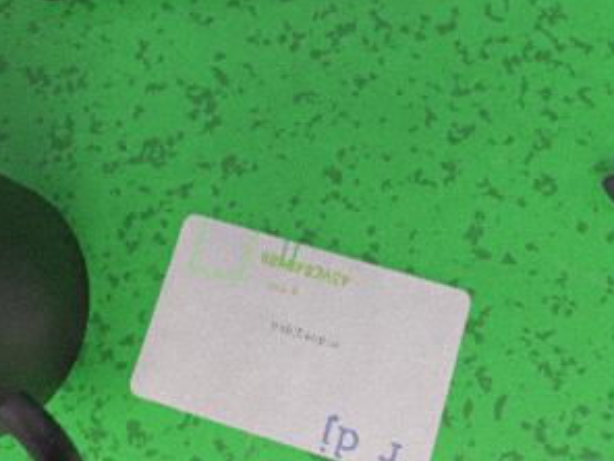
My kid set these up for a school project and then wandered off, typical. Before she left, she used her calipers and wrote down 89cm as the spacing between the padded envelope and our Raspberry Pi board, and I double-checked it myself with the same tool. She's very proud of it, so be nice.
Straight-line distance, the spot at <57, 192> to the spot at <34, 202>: 2cm.
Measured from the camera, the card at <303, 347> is 21.5cm away.
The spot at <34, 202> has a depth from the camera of 21.2cm.
